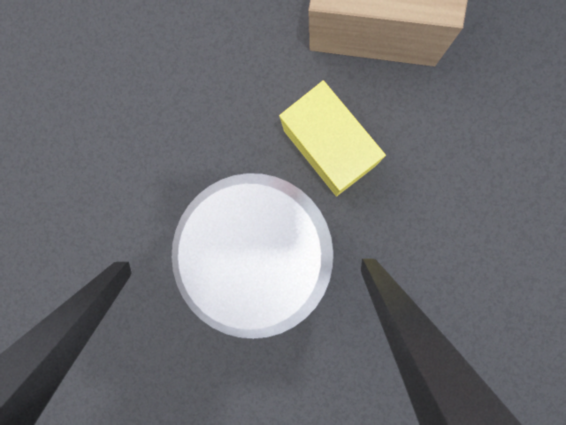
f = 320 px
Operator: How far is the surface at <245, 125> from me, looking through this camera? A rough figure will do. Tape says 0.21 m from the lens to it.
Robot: 0.21 m.
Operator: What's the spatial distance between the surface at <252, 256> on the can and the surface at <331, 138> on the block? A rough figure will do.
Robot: 0.11 m.
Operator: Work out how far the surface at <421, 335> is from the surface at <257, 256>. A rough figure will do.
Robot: 0.04 m.
